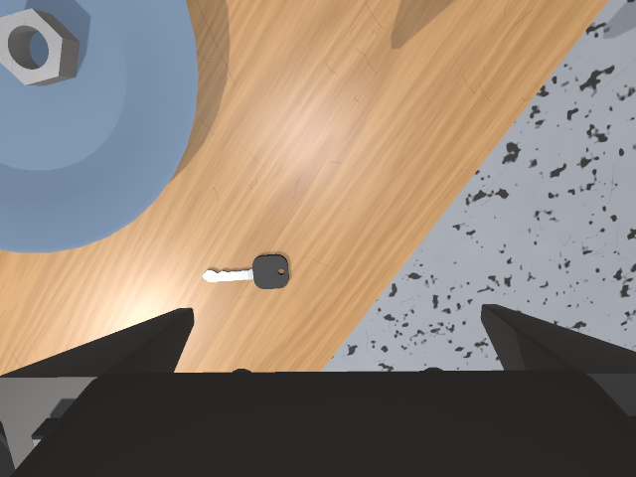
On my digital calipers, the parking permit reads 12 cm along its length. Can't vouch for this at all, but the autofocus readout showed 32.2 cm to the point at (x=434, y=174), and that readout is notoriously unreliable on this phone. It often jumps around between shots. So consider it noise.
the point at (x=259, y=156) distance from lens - 26 cm
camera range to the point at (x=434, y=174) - 26.1 cm
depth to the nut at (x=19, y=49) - 23.3 cm
